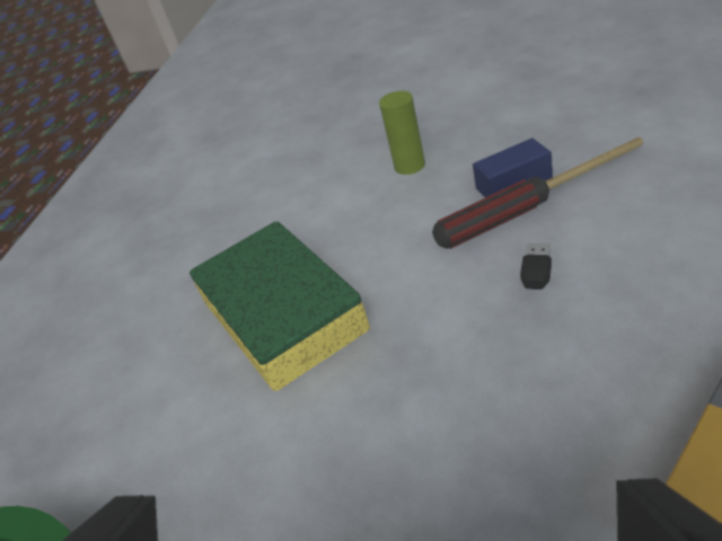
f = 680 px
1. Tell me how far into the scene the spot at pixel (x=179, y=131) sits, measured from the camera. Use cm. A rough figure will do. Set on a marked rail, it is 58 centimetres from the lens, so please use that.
58 centimetres, going by the figure you gave.
